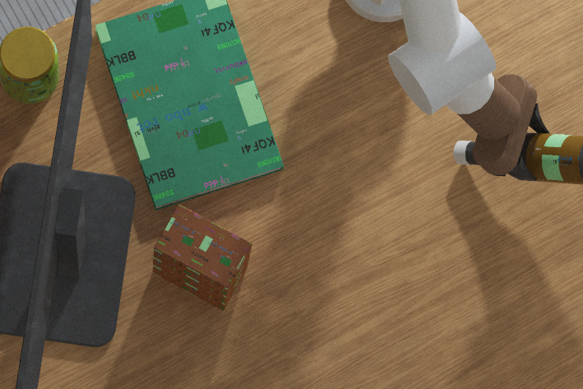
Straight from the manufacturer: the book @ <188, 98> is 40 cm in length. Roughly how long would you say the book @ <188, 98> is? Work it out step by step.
Real size = 40.0 cm (your figure)
Answer: 40.0 cm
